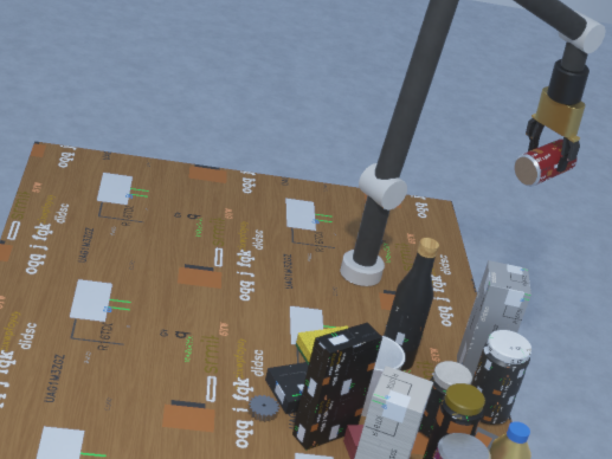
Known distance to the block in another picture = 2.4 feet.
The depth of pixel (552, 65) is 18 feet.
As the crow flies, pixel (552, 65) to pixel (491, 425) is 13.1 feet.
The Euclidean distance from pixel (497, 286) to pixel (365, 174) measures 1.1 feet.
